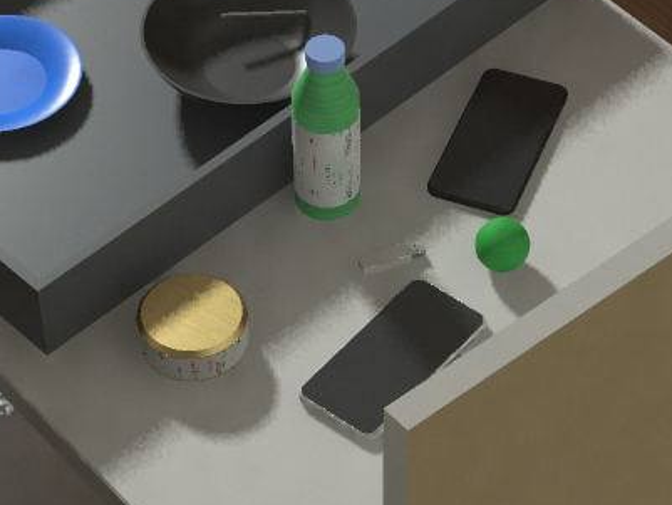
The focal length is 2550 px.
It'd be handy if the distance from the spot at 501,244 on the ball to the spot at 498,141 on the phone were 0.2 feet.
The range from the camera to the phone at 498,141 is 6.8 feet.
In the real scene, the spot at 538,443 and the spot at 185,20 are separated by 2.5 feet, point to point.
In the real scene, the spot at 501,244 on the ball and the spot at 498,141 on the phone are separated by 0.5 feet, point to point.
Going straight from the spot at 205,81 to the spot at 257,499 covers 1.4 feet.
